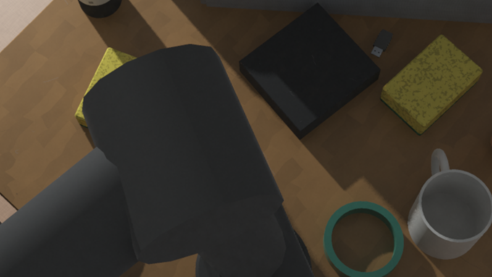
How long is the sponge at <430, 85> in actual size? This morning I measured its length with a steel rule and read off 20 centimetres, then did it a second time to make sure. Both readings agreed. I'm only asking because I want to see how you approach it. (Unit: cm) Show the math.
Actual span = 20.0 cm, as given
There's nothing to calculate: the length is 20.0 cm.
